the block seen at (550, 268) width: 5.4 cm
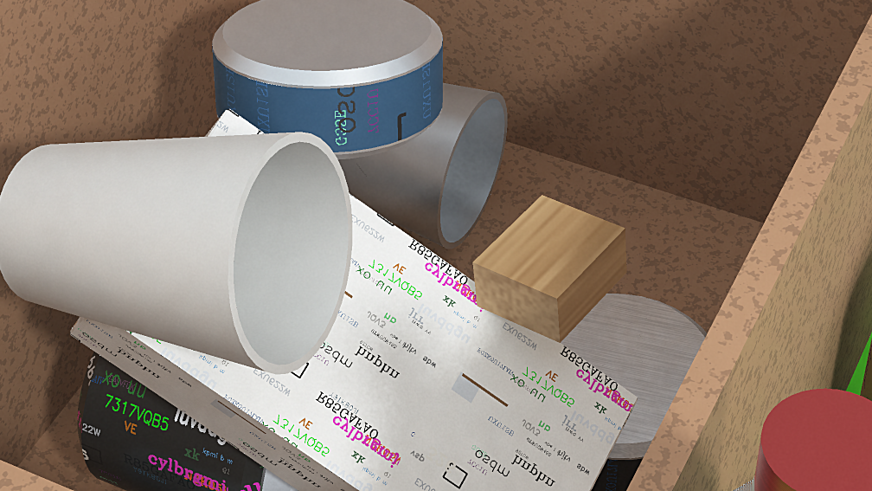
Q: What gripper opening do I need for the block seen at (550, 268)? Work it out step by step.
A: True size = 5.4 cm, as given
There's nothing to calculate: the width is 5.4 cm.
